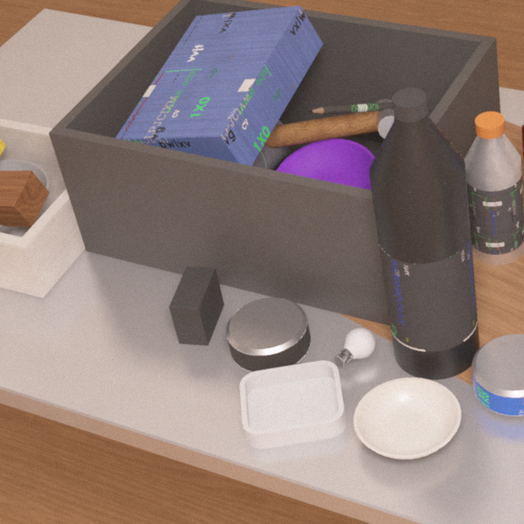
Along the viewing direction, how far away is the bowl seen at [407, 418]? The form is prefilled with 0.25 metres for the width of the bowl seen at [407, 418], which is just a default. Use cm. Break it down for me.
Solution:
Actual size ≈ 10.2 cm
Edges: (354, 418), (460, 418)
Apparent size = 460 − 354 = 106 px
Focal length ≈ 1400 px
Distance = focal length × actual size ÷ apparent size = 1400 × 10.2 ÷ 106 = 134.7 cm
